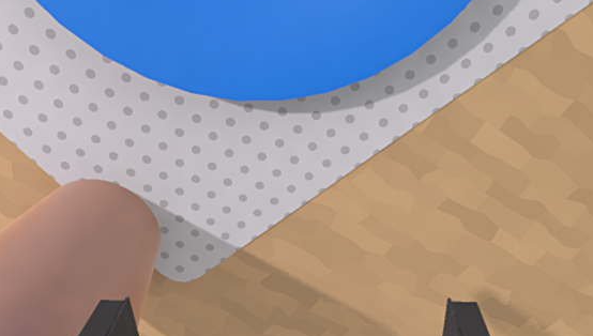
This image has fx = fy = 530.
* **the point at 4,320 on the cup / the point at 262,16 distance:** 4.9 inches.
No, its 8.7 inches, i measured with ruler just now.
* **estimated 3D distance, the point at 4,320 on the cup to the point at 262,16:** 8.7 inches.
